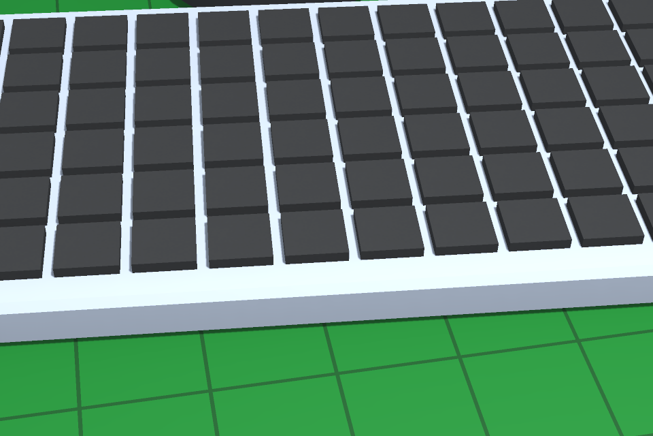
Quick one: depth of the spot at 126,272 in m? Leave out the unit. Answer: 0.298
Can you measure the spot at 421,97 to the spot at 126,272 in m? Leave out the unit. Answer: 0.104
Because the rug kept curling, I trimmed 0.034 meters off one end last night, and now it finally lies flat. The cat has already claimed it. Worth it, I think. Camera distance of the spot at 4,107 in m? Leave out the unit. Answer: 0.341
